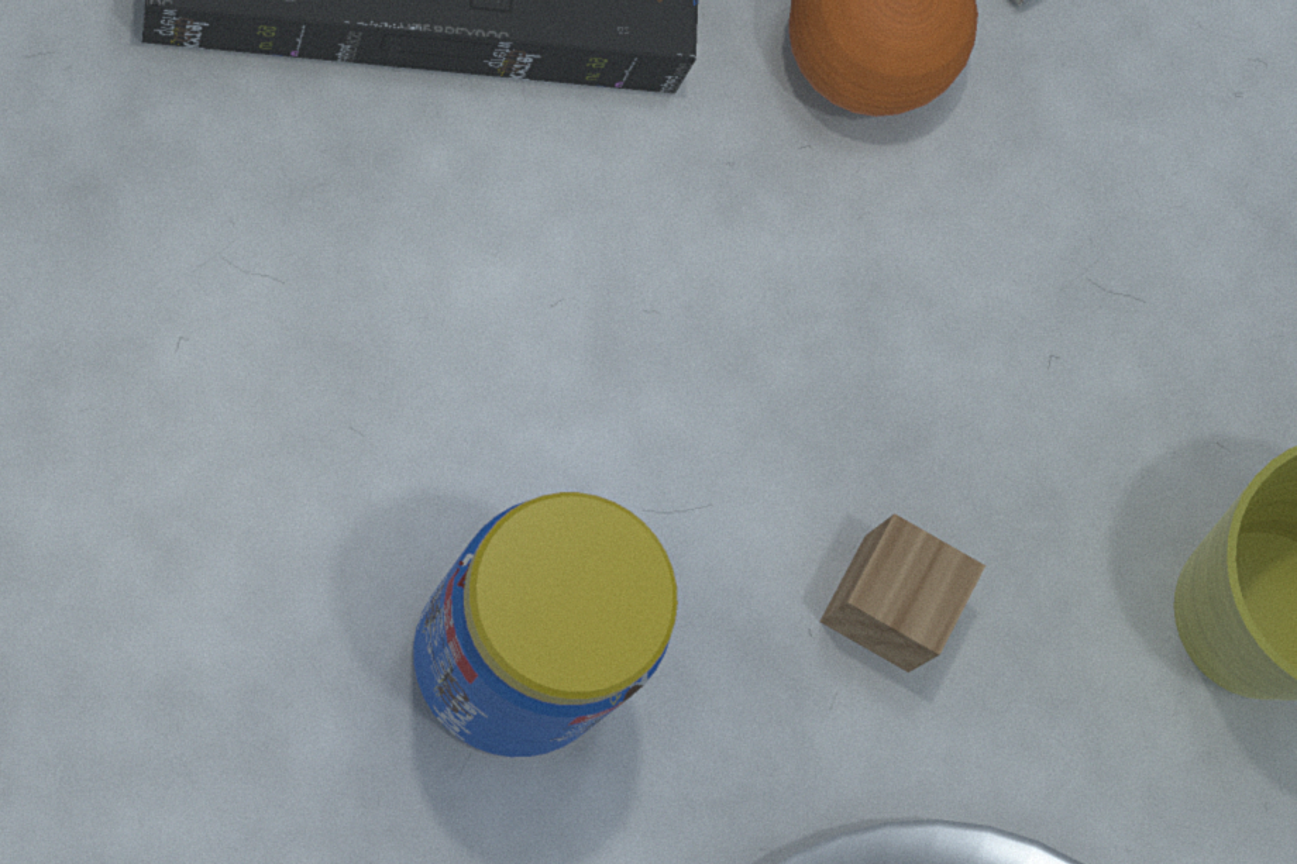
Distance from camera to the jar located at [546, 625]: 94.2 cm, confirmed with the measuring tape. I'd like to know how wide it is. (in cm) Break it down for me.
Depth ≈ 94.2 cm (as stated)
Edge pixels: (459, 558), (633, 694)
Apparent size = √((633 - 459)² + (694 - 558)²) = 221 px
Focal length ≈ 2970 px
Real size = depth × apparent size / focal length = 94.2 × 221 / 2970 = 7.0 cm
